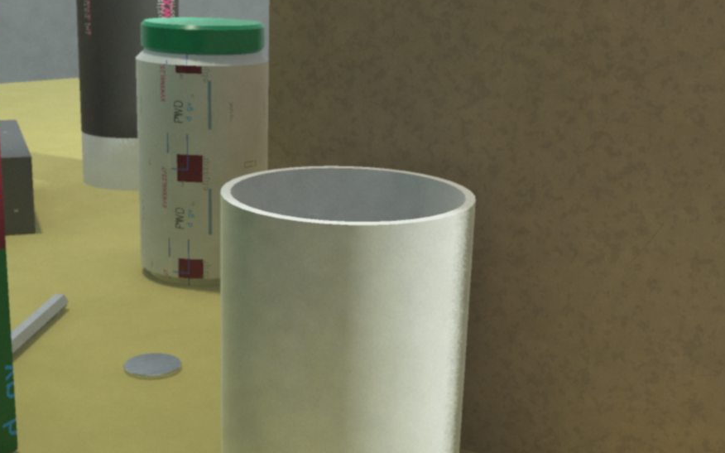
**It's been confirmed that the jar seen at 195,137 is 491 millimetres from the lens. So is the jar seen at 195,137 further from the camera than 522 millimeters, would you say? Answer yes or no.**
No

